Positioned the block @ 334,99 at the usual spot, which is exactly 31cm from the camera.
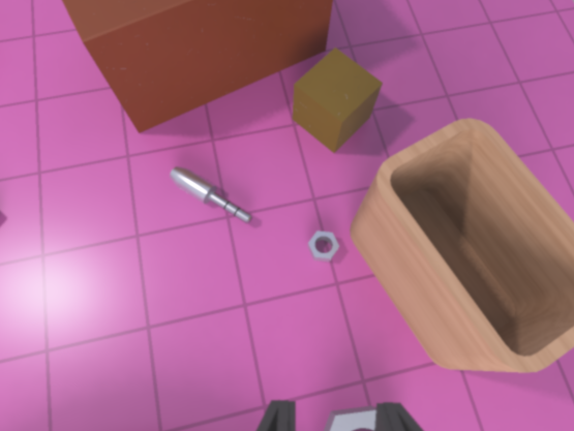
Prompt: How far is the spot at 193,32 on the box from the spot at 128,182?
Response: 12.9cm

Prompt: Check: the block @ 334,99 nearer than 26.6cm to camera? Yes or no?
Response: no

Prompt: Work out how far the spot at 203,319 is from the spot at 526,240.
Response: 22.6cm

